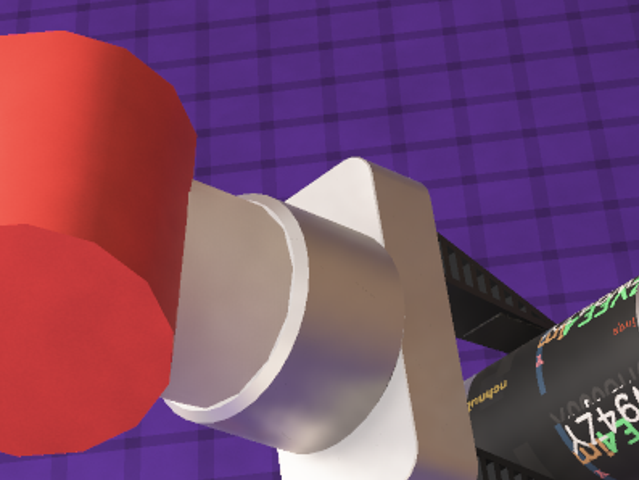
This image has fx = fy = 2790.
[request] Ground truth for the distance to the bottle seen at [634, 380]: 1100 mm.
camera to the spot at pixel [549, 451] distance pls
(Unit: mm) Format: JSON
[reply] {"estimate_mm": 1130}
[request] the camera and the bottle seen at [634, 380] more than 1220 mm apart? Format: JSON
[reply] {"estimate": false}
